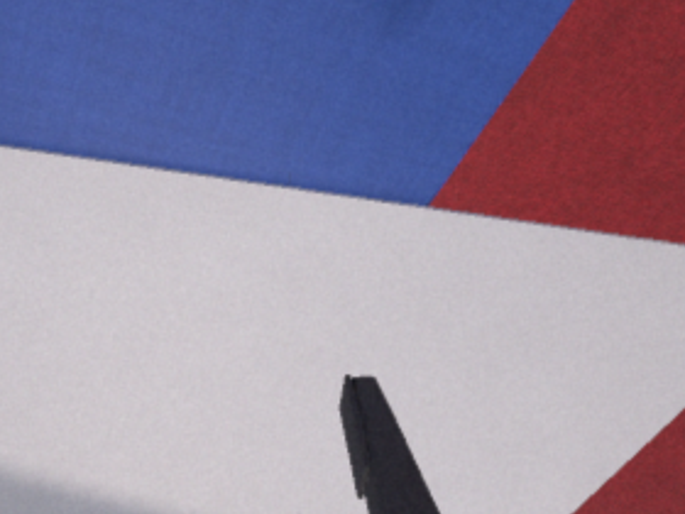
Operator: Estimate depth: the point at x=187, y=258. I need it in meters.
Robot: around 0.156 m
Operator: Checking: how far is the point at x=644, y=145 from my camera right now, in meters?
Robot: around 1.053 m
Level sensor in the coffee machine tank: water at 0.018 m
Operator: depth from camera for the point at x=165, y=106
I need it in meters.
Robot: around 0.132 m
